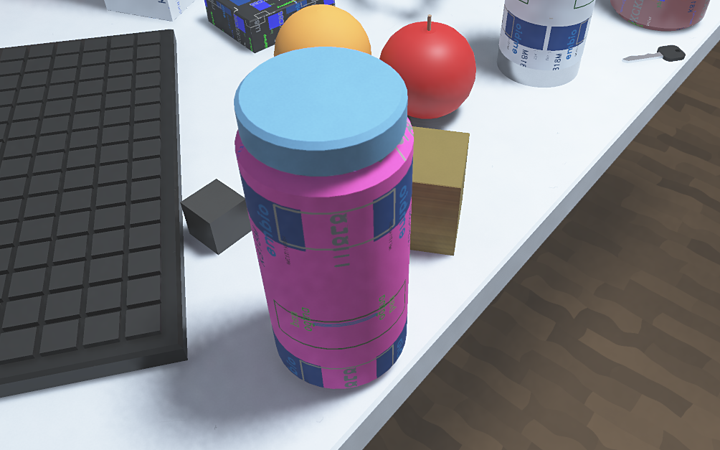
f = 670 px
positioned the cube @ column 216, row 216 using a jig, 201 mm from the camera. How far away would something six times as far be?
That comes to 1206 mm.
